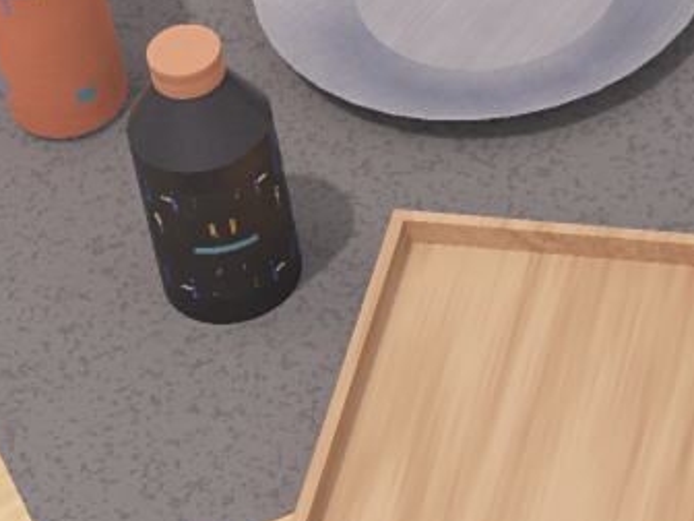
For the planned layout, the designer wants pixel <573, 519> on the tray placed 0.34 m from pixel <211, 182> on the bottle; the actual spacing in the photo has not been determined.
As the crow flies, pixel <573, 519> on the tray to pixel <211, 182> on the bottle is 0.2 m.
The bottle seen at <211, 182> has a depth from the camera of 1.72 m.
